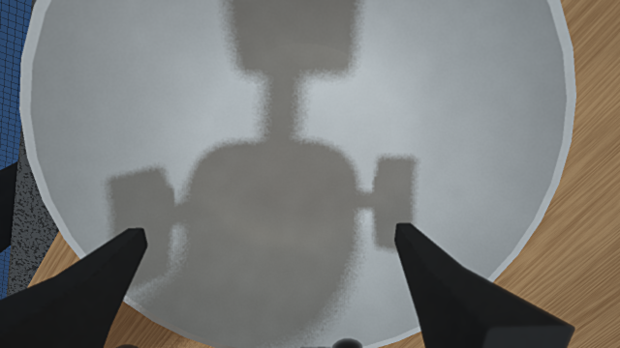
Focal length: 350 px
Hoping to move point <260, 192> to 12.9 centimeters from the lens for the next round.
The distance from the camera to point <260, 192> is 16.3 centimeters.
